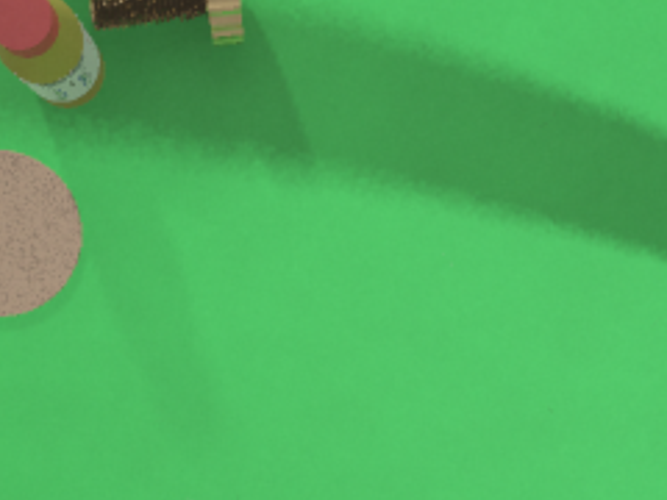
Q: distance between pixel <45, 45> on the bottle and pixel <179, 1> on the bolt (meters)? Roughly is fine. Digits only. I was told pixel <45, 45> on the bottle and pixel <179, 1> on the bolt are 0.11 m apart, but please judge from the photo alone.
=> 0.09
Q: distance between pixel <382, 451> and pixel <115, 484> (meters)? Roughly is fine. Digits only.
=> 0.16
